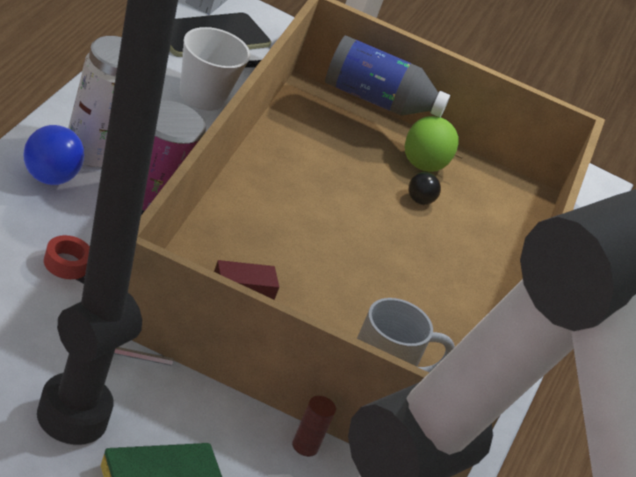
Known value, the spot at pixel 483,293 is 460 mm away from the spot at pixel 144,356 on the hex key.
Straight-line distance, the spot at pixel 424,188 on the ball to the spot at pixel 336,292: 227 mm.
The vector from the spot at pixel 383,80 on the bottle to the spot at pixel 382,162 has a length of 108 mm.
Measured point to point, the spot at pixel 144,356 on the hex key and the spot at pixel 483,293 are 460 mm apart.
